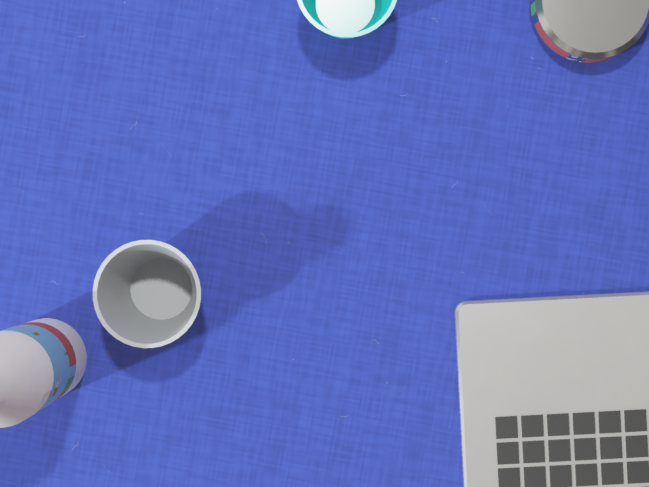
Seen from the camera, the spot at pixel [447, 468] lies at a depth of 93.6 centimetres.
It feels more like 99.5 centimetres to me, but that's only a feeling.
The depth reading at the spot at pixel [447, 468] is 93.6 centimetres.
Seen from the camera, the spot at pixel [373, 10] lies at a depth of 92.8 centimetres.
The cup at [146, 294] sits 93.1 centimetres from the camera.
